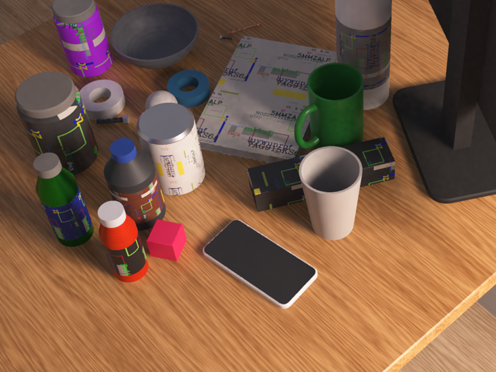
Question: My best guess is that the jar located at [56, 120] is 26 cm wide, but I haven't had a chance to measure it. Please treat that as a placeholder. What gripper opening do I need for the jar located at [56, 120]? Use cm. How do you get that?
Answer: Depth ~ 116.1 cm
Edges: (27, 135), (86, 112)
Span in pixels = sqrt((86 - 27)**2 + (135 - 112)**2) = 63 px
Focal length ~ 880 px
Actual span = depth * span in pixels / focal length = 116.1 * 63 / 880 = 8.3 cm
